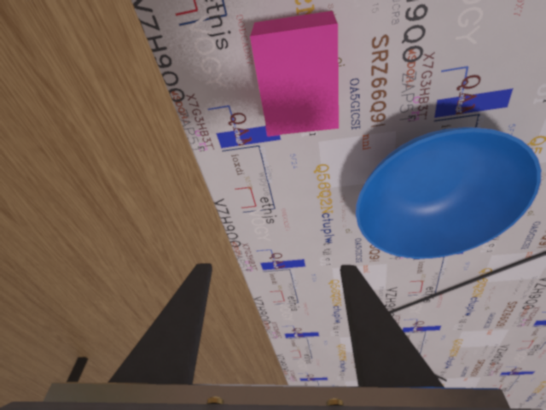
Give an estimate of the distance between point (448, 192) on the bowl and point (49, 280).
239.2 centimeters
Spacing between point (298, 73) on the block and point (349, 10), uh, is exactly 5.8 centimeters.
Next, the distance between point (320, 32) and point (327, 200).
17.6 centimeters
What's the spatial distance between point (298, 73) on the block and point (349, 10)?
5.8 centimeters
